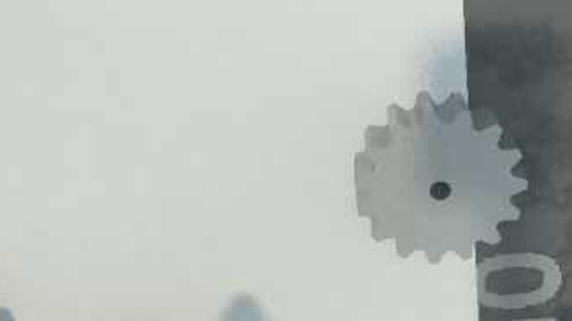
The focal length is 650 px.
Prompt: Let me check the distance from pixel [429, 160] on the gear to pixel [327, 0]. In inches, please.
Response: 1.9 inches

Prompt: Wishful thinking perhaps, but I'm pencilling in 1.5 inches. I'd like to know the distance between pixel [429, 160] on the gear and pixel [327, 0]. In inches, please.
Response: 1.9 inches

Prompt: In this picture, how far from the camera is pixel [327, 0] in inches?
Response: 6.7 inches

